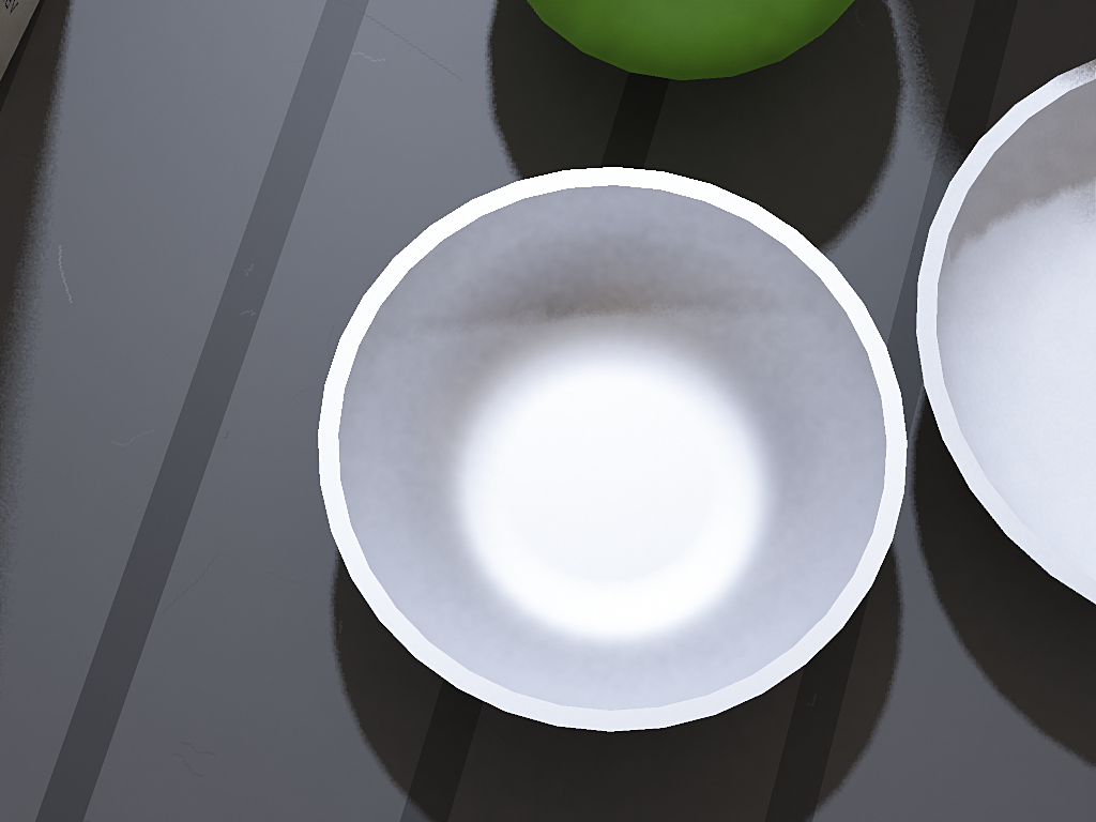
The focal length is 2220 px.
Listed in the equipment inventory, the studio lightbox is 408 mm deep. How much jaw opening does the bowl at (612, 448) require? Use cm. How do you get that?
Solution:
Distance ≈ 32.9 cm
Edges: (408, 245), (815, 652)
Apparent size = √((815 − 408)² + (652 − 245)²) = 576 px
Physical size = distance × apparent size ÷ focal length = 32.9 × 576 ÷ 2220 = 8.5 cm
